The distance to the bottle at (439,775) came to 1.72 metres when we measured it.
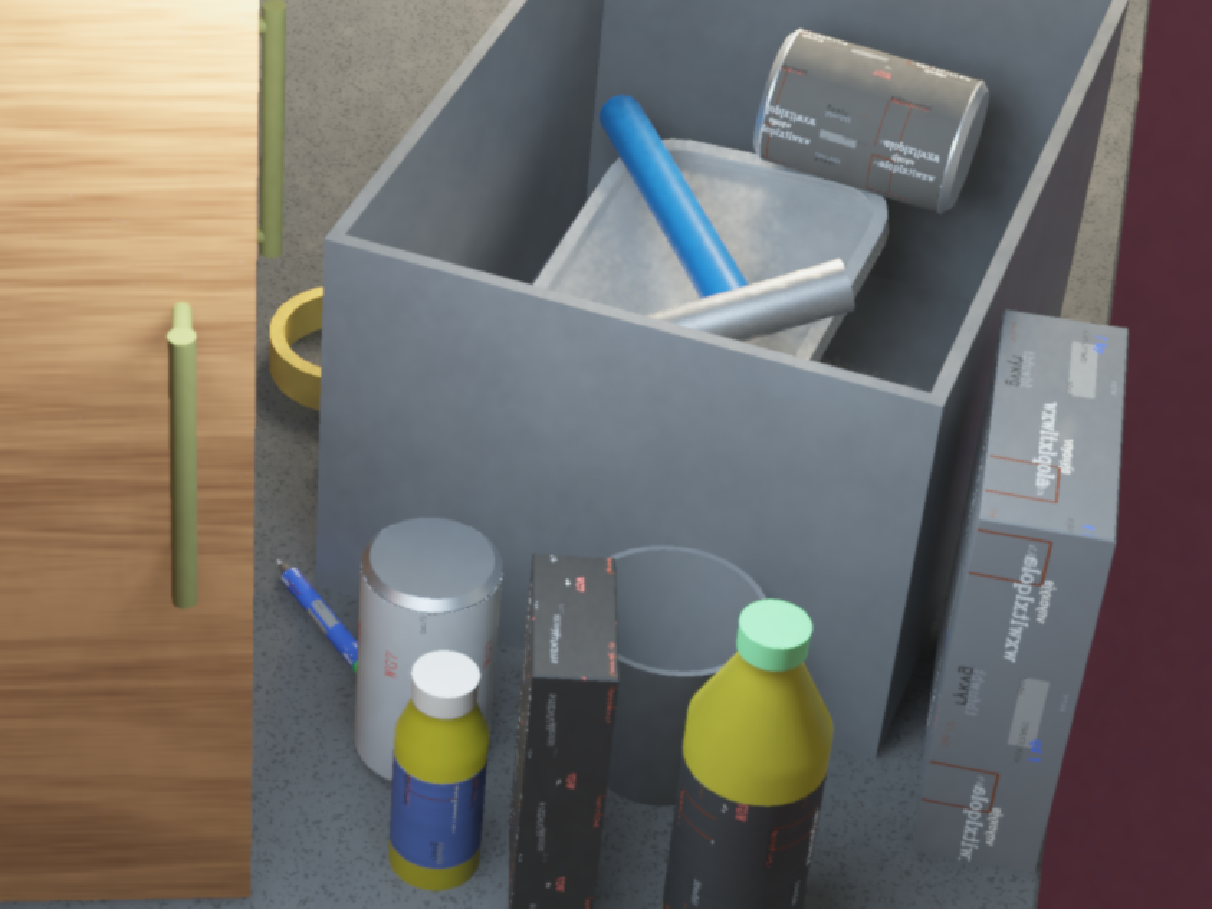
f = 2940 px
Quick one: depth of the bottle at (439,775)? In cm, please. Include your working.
Depth = 172.0 cm, as given
So the depth is 172.0 cm.
